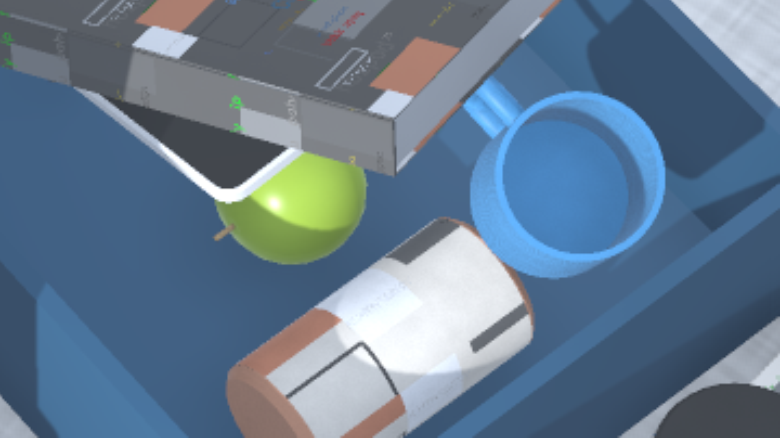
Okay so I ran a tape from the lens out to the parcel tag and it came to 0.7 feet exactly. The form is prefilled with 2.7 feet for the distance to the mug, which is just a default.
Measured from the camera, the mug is 8.1 feet away.
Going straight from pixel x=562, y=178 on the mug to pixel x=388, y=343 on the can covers 0.3 feet.
